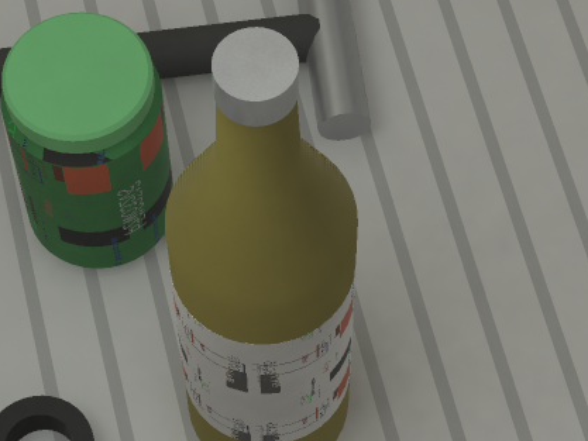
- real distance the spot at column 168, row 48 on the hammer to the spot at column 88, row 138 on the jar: 0.15 m.
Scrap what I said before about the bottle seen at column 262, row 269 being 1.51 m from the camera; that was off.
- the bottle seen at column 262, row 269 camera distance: 0.76 m.
